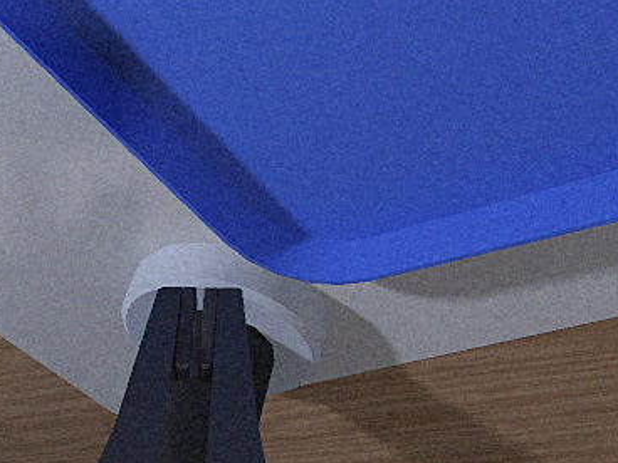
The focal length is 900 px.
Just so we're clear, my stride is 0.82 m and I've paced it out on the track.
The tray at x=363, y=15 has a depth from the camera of 0.262 m.
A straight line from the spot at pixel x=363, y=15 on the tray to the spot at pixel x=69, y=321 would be 0.252 m long.
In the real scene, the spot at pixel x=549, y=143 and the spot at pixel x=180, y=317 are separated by 0.182 m, point to point.
